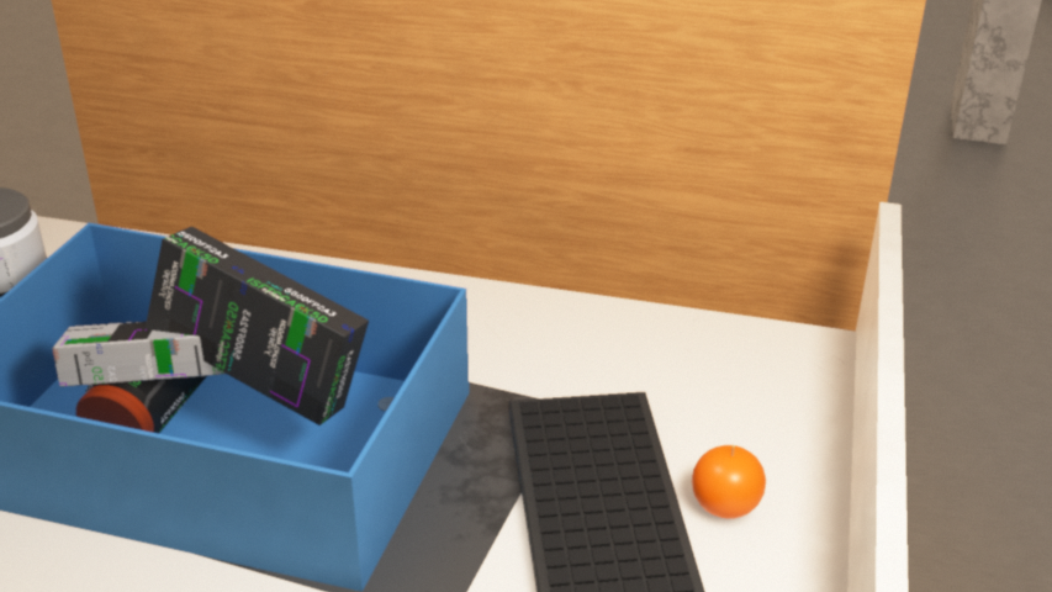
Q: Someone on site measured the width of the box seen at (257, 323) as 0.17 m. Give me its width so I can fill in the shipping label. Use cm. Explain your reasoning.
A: Real span = 17.0 cm, as given
No estimate is needed, so the answer is 17.0 cm.
